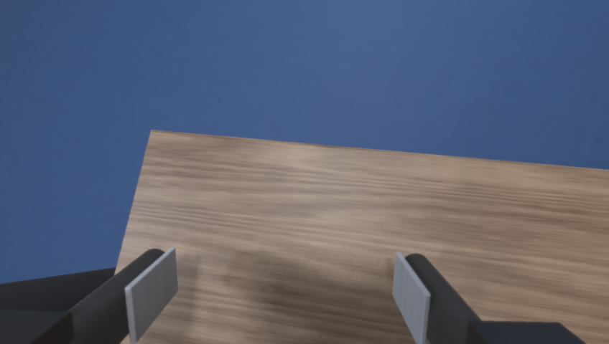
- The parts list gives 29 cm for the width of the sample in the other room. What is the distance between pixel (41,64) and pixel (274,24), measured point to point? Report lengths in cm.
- 90.6 cm
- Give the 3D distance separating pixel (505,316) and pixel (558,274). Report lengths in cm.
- 3.2 cm
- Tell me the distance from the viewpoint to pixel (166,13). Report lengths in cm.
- 107.3 cm
